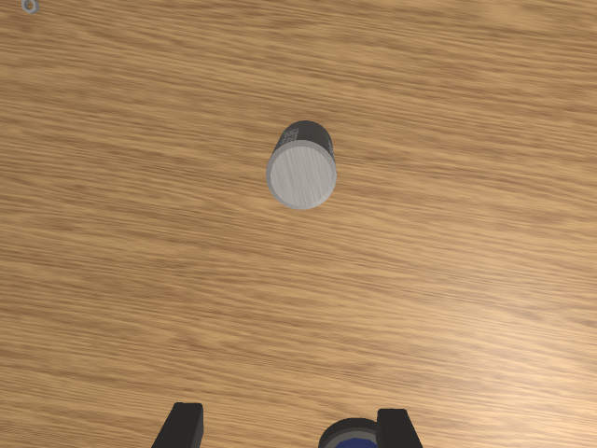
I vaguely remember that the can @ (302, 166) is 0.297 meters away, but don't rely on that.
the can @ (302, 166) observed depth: 0.388 meters
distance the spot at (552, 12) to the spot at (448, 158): 0.155 meters
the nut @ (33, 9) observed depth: 0.482 meters
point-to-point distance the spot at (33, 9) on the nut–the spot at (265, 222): 0.291 meters
